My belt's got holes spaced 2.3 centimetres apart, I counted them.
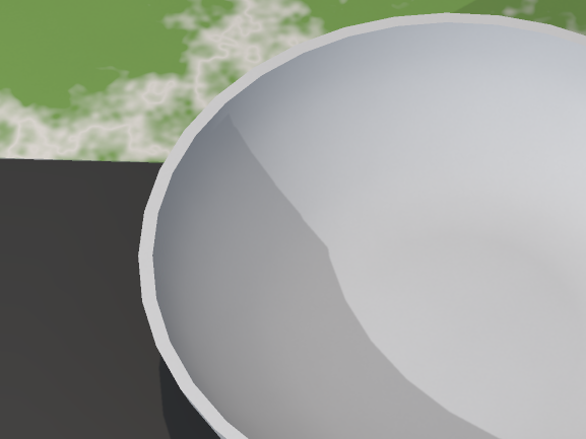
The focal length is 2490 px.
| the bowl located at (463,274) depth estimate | 56.4 centimetres. |
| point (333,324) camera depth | 55.6 centimetres. |
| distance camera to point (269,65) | 56.4 centimetres. |
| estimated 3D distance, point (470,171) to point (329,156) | 3.3 centimetres. |
